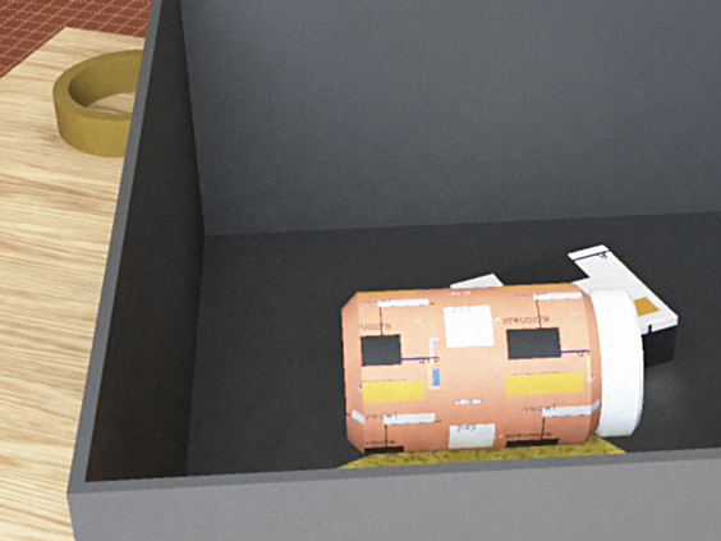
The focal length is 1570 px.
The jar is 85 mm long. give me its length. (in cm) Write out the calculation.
Actual size: about 8.5 cm (your figure)
There's nothing to calculate: the length is 8.5 cm.
